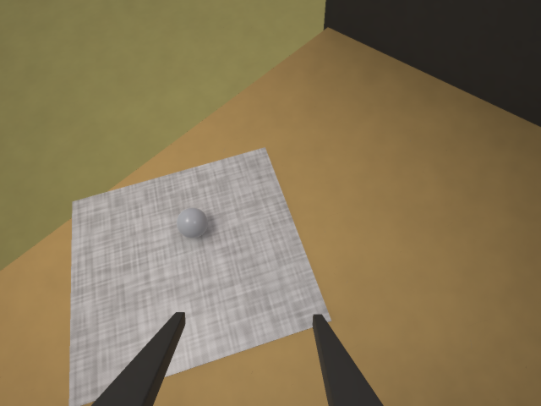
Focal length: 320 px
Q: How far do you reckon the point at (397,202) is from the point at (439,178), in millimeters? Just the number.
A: 84
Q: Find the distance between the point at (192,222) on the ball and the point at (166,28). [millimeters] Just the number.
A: 2228
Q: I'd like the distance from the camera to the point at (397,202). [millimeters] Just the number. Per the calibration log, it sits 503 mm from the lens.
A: 503
